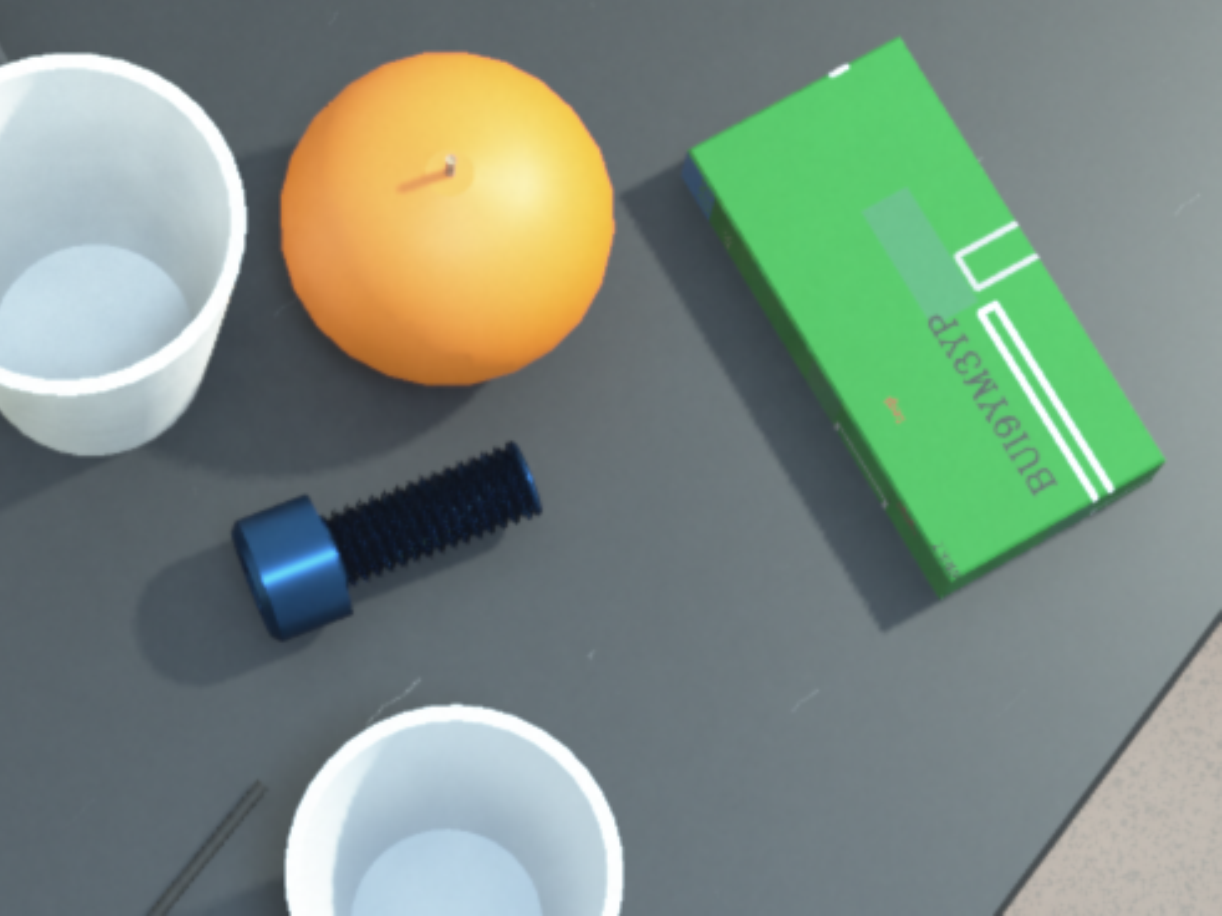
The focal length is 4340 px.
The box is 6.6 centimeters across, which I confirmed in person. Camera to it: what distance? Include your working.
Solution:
Real span ~ 6.6 cm (as stated)
Edges: (809, 382), (1031, 247)
Apparent span = sqrt((1031 - 809)**2 + (382 - 247)**2) = 260 px
Depth = focal length * real span / apparent span = 4340 * 6.6 / 260 = 110.2 cm
